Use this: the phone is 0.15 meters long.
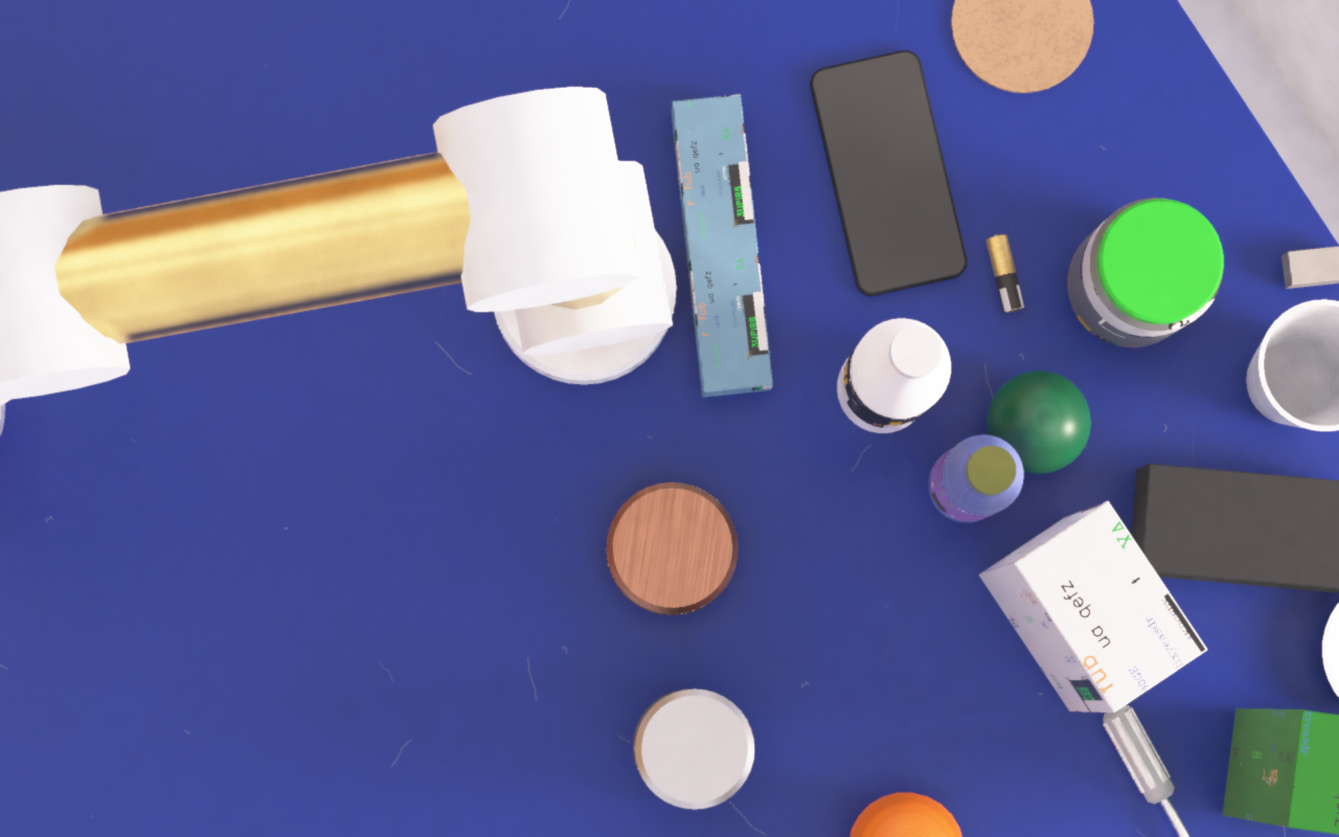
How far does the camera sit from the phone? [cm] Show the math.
Actual size = 15.0 cm (as stated)
Edge pixels: (862, 59), (914, 285)
Size in the image = √((914 − 862)² + (285 − 59)²) = 232 px
Focal length ≈ 3310 px
Distance from the camera = focal length × actual size / size in the image = 3310 × 15.0 / 232 = 214.0 cm
